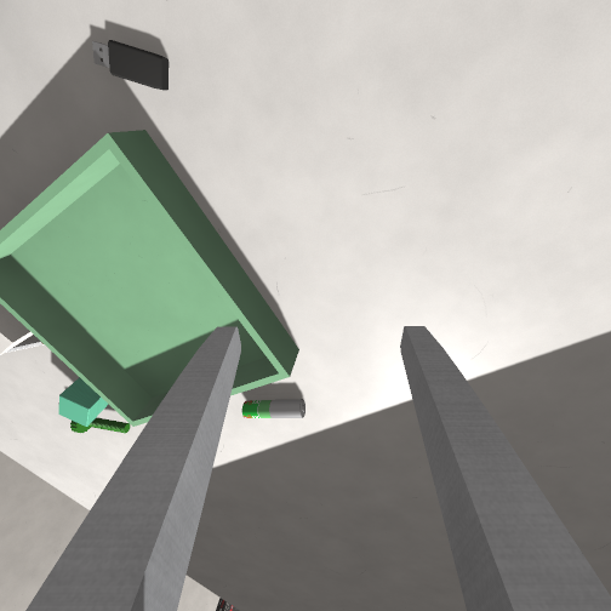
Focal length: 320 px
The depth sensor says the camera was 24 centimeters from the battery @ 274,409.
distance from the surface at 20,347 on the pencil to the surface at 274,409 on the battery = 22 centimeters
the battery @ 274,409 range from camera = 24 centimeters
